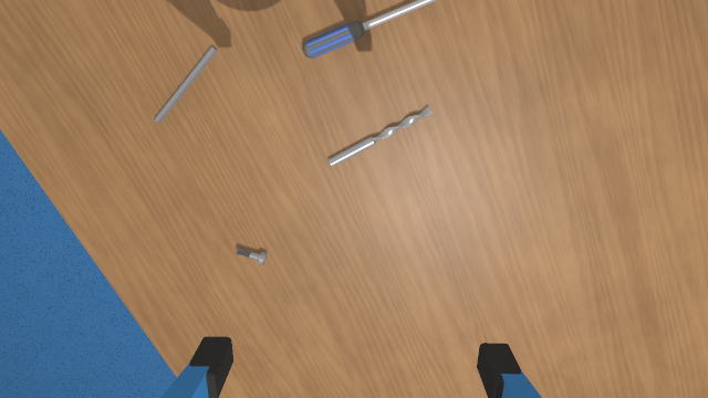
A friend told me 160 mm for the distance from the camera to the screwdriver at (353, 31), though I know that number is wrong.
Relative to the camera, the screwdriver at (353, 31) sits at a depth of 295 mm.
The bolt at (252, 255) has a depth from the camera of 365 mm.
